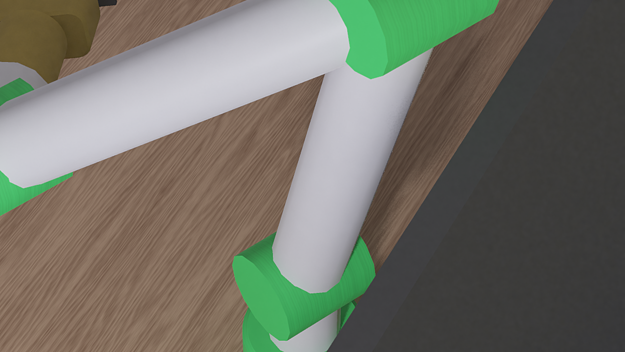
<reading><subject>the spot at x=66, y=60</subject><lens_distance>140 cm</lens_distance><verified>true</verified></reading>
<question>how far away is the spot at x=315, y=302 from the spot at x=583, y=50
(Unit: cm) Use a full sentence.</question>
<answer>The vector from the spot at x=583, y=50 to the spot at x=315, y=302 has a length of 26 cm.</answer>
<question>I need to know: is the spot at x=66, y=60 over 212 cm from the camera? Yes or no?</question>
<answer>no</answer>
